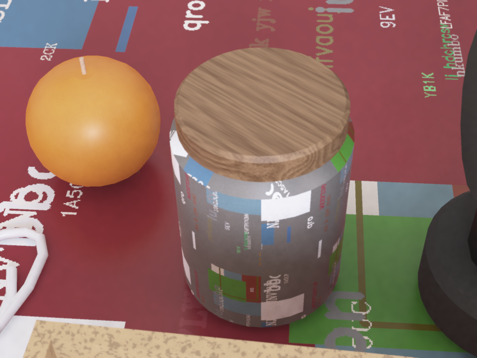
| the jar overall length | 14 cm |
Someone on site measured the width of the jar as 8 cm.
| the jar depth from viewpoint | 33 cm |
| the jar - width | 8 cm |
